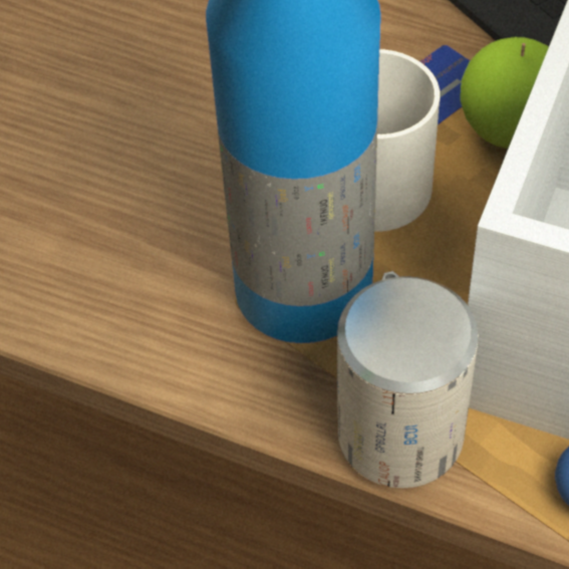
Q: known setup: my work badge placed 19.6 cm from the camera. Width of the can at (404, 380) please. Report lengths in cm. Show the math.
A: Distance ≈ 67.2 cm
Edge pixels: (338, 382), (471, 382)
Apparent span = 471 - 338 = 133 px
Focal length ≈ 1270 px
True span = distance × apparent span / focal length = 67.2 × 133 / 1270 = 7.0 cm
